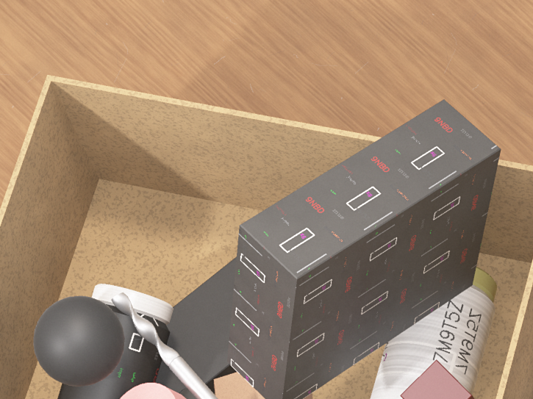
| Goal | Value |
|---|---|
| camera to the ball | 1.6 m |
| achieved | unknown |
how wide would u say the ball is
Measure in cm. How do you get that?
Depth ≈ 186.9 cm
Edges: (33, 341), (123, 341)
Size in pixels = 123 - 33 = 90 px
Focal length ≈ 2560 px
True size = depth × size in pixels / focal length = 186.9 × 90 / 2560 = 6.6 cm
